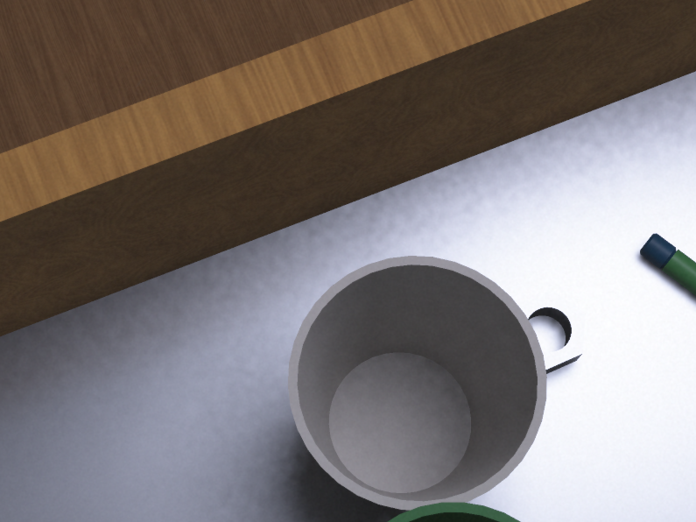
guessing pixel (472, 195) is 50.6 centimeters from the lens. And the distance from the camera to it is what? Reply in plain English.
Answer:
It's 64.8 centimeters away.
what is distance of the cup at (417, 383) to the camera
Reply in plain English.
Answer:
Roughly 62.5 centimeters.
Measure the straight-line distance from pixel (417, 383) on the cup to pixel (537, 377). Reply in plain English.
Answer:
Estimated: 8.6 centimeters.
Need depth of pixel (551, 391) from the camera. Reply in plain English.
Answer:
63 centimeters.
